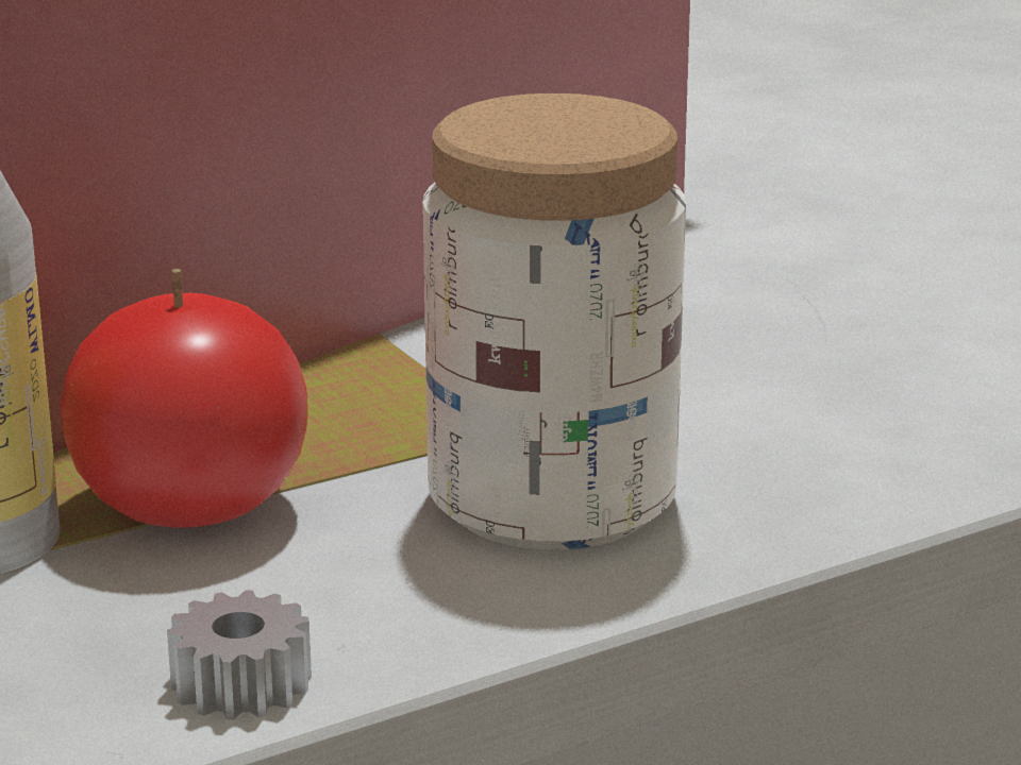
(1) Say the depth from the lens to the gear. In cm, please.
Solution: The camera is 52.9 cm from the gear.
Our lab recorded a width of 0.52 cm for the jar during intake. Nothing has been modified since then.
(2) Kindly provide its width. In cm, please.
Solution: It looks closer to 6.8 cm, so I'd double-check that 0.52 cm.
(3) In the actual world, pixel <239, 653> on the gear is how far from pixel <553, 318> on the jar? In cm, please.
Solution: I'd say 11.8 cm.
